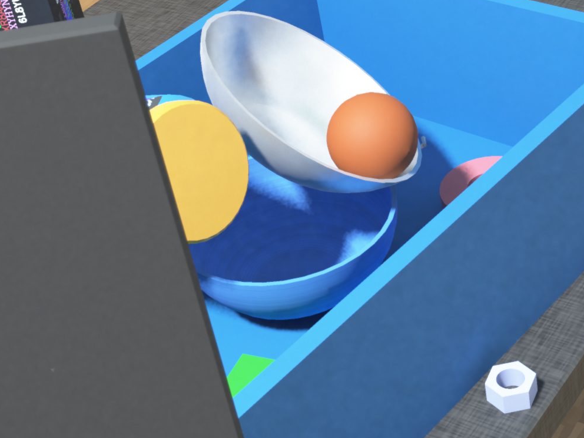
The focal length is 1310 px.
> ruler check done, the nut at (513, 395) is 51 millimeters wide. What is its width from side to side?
51 millimeters.
